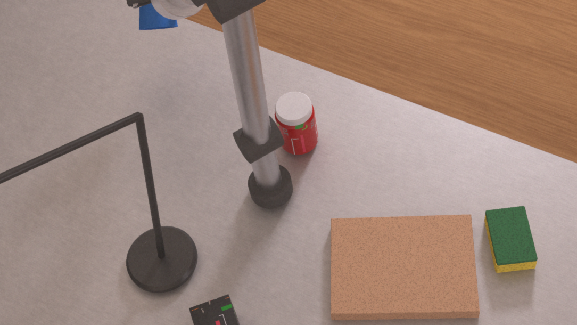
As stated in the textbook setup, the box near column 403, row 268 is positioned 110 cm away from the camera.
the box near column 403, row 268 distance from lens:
110 cm
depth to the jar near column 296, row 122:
116 cm
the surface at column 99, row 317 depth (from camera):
113 cm
